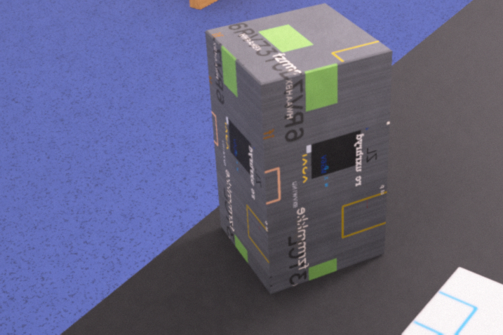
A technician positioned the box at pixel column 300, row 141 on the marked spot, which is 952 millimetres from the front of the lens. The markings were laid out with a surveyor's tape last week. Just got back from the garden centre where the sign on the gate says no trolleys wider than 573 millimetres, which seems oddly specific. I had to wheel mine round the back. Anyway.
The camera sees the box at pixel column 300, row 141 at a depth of 952 millimetres.
